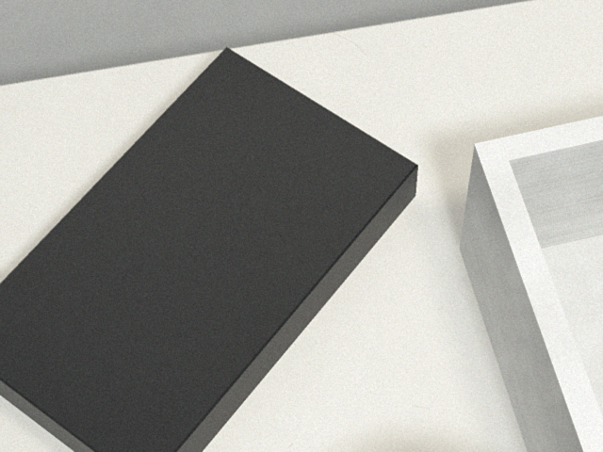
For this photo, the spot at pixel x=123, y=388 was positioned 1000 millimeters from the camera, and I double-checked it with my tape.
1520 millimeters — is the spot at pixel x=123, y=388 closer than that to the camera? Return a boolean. true
